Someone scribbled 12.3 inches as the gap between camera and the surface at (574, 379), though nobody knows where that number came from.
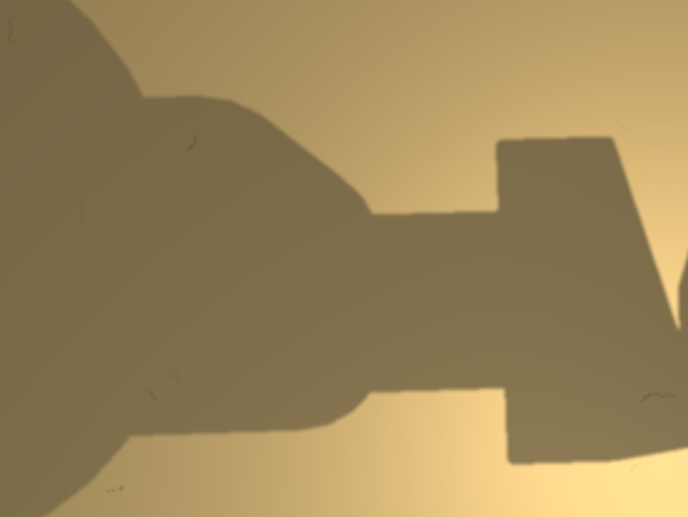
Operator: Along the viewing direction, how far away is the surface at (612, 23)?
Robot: 8.1 inches.
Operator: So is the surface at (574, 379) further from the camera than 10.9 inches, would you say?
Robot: No.
